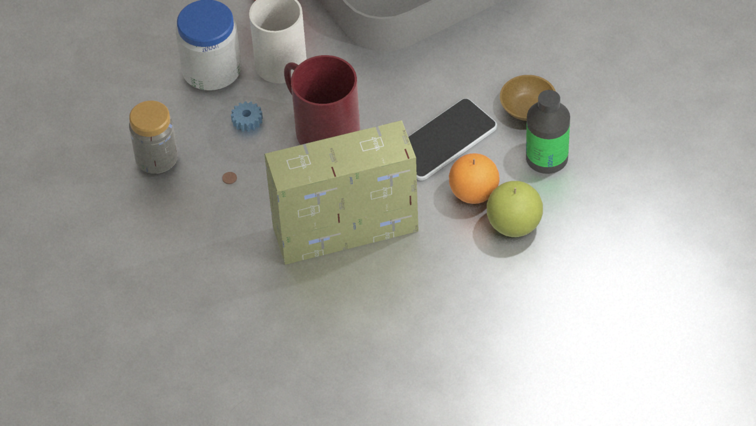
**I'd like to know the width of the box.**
0.2 m

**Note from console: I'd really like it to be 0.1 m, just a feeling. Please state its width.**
0.2 m

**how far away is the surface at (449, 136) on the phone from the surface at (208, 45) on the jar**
0.36 m

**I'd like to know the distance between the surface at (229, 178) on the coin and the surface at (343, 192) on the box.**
0.24 m

